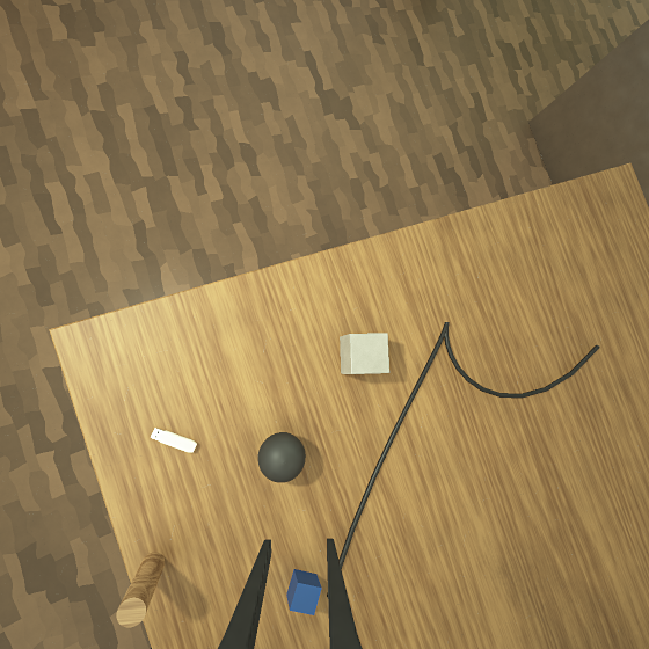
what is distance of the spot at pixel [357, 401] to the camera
approximately 0.492 metres
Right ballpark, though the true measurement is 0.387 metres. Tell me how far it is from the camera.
0.387 metres
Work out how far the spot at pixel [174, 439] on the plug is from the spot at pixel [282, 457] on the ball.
approximately 0.103 metres
